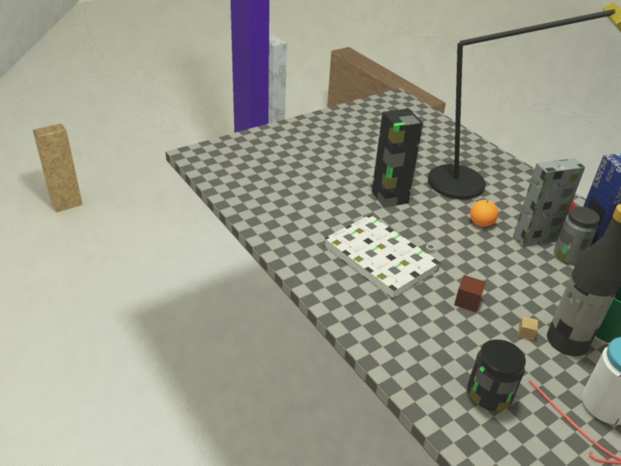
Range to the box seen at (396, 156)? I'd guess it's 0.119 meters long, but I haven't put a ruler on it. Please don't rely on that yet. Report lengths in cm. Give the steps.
True size: about 22.6 cm
Opposite edges: (390, 206), (403, 109)
Apparent size = sqrt((403 - 390)^2 + (206 - 109)^2) = 98 px
Focal length: about 620 px
Distance = focal length * true size / apparent size = 620 * 22.6 / 98 = 143.0 cm
